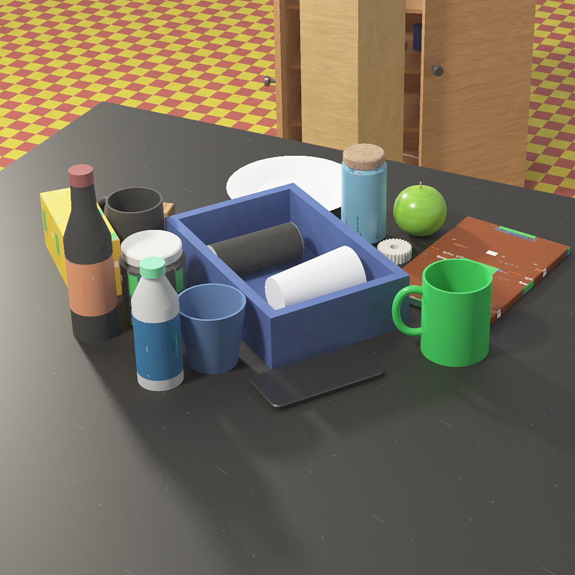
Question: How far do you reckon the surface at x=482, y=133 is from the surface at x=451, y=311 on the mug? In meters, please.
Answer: 2.21m.

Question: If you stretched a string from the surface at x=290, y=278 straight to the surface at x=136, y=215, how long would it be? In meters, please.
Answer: 0.24m.

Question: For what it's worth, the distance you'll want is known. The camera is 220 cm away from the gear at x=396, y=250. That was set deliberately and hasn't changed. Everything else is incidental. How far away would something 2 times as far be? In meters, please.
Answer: 4.4m.

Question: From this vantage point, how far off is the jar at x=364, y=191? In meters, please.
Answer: 2.19m.

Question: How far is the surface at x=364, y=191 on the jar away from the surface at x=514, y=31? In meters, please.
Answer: 1.95m.

